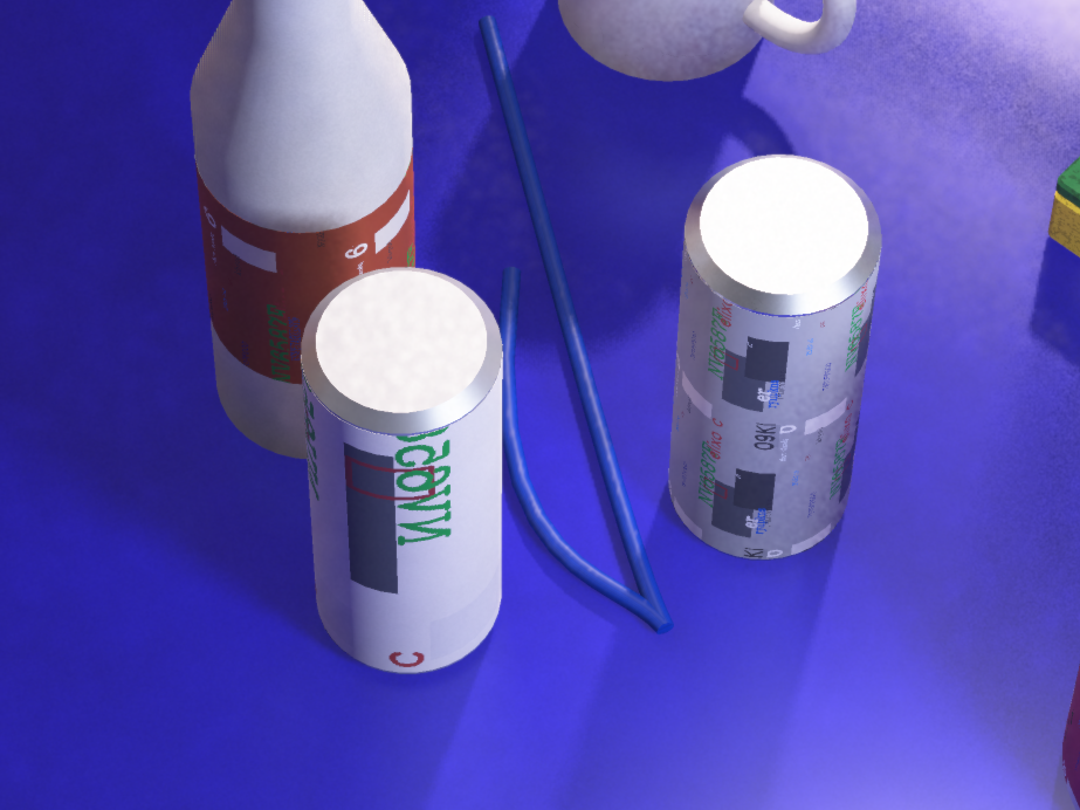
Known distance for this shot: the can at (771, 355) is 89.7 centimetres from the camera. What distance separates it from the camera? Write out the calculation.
Depth ~ 89.7 cm (as stated)
There's nothing to calculate: the depth is 89.7 cm.
